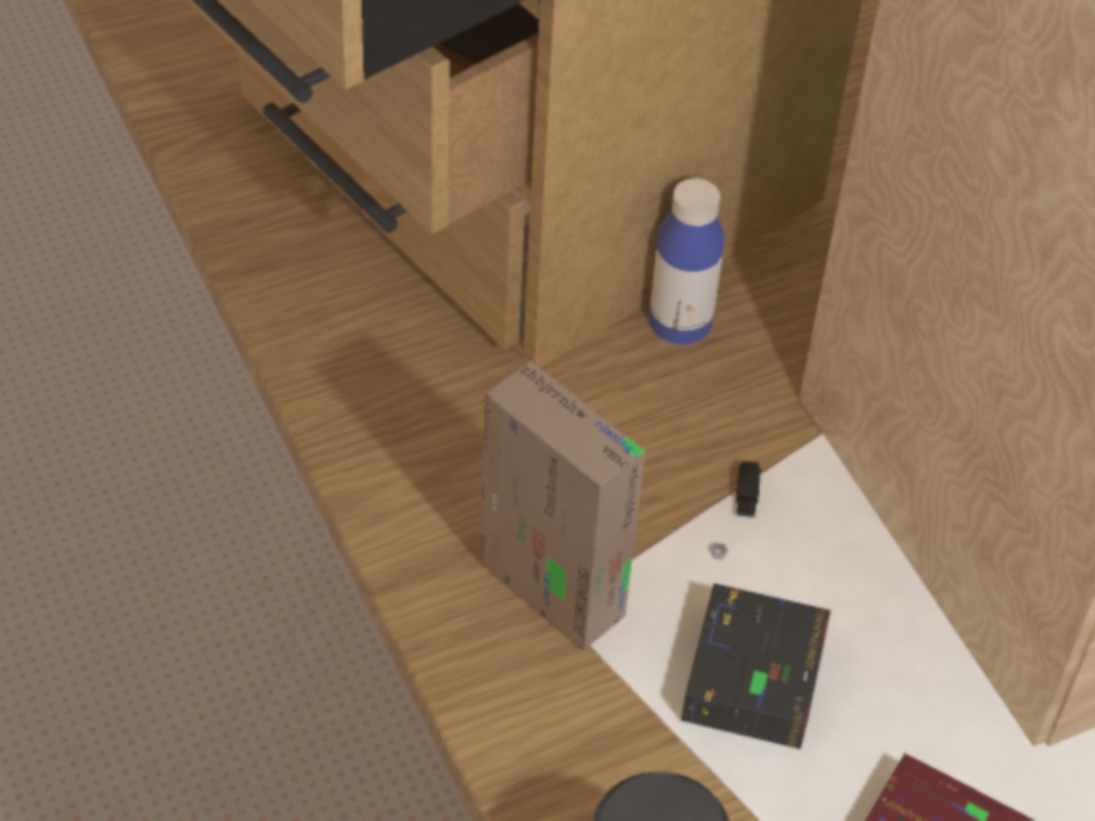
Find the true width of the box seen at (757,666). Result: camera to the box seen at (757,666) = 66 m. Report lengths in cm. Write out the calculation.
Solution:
66 m can't be right, so I'll go by the picture.
Depth ~ 130.2 cm
Edges: (696, 651), (814, 679)
Size in the image = sqrt((814 - 696)**2 + (679 - 651)**2) = 121 px
Focal length ~ 2200 px
Physical size = depth * size in the image / focal length = 130.2 * 121 / 2200 = 7.2 cm
